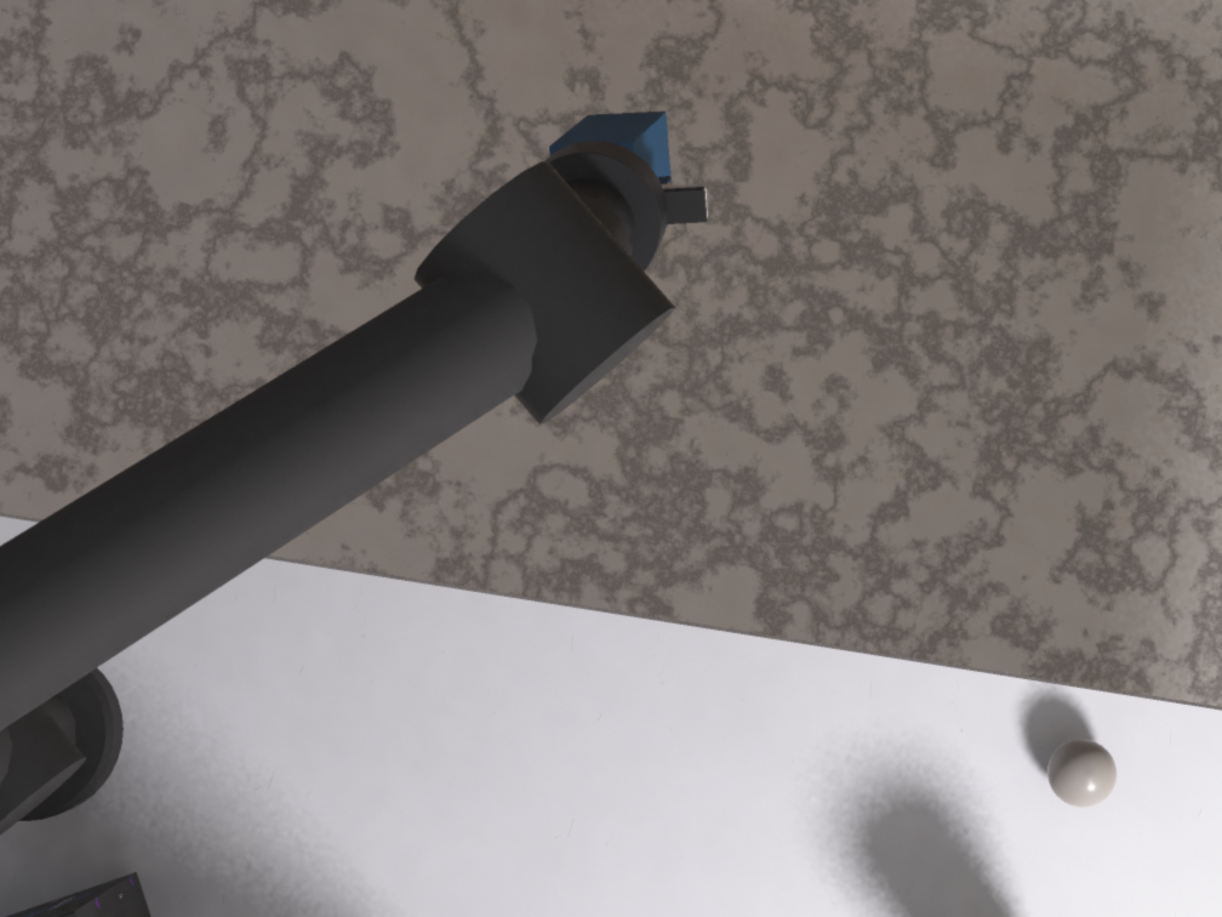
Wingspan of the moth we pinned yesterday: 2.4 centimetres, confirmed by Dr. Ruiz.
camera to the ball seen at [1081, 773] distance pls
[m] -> 1.29
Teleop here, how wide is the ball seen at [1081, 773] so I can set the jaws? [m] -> 0.04
